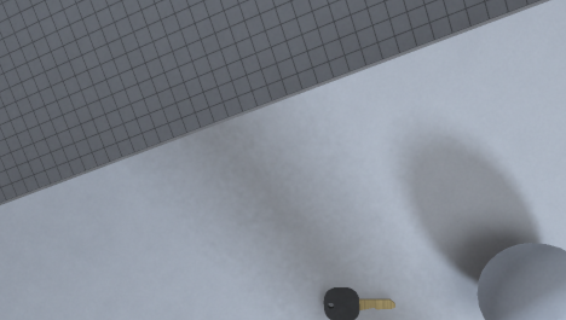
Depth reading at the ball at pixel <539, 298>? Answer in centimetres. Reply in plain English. Looks like 19 centimeters.
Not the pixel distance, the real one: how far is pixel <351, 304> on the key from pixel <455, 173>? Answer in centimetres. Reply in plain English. Just about 10.2 centimeters.
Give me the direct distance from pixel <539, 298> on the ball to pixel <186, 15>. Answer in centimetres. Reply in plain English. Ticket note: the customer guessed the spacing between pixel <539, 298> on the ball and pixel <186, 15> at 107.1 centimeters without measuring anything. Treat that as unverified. I get 102.2 centimeters.
